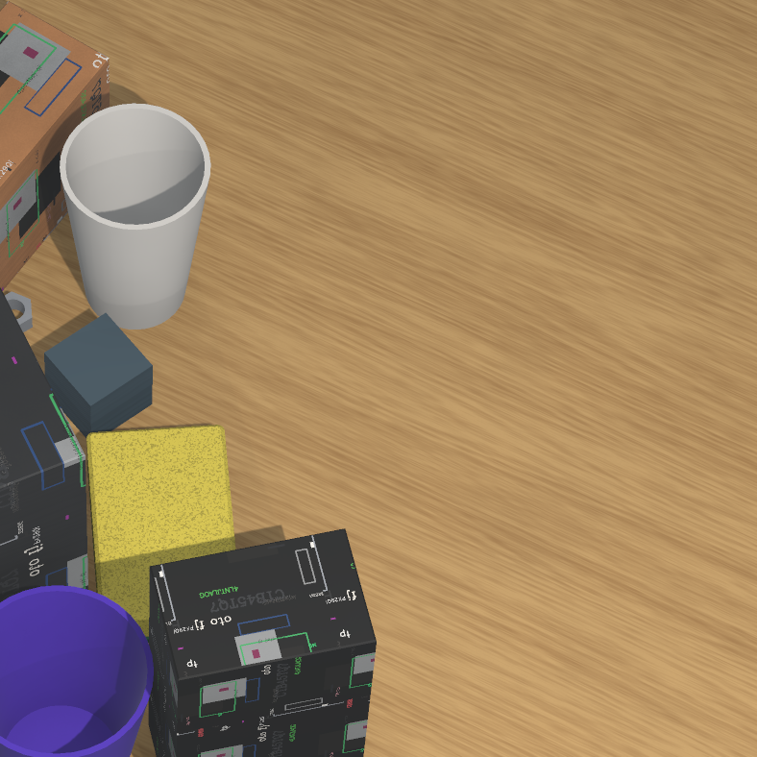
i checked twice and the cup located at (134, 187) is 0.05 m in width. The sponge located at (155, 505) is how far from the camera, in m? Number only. 1.44
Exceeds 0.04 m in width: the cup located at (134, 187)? yes
